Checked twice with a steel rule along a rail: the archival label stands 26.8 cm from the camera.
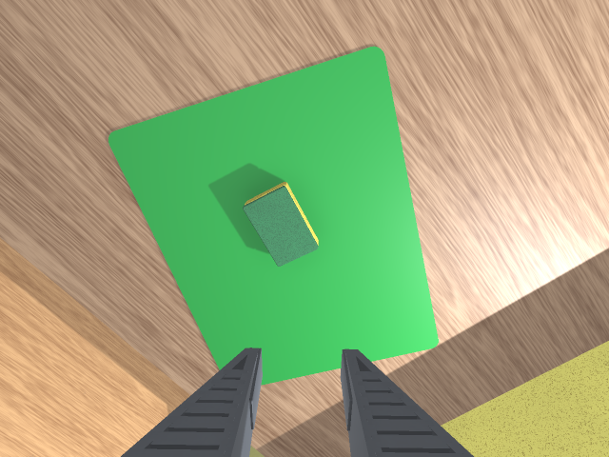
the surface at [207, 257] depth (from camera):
45.2 cm
